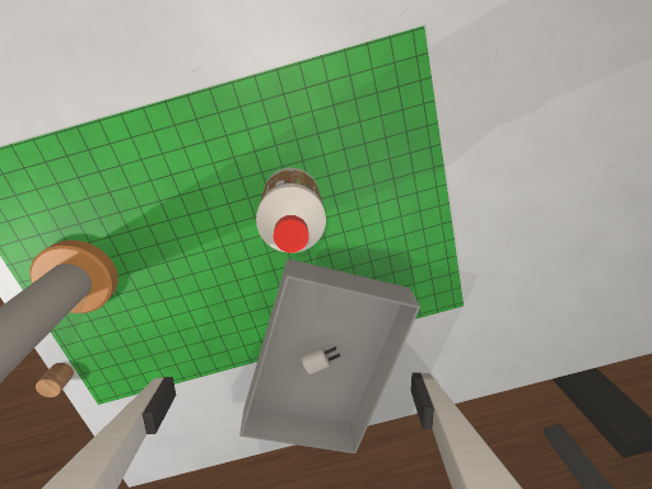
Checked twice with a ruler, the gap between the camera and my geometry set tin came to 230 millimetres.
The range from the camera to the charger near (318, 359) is 511 millimetres.
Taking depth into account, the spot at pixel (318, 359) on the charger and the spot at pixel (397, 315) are 122 millimetres apart.
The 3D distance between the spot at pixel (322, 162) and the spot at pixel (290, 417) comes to 382 millimetres.
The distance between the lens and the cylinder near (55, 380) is 484 millimetres.
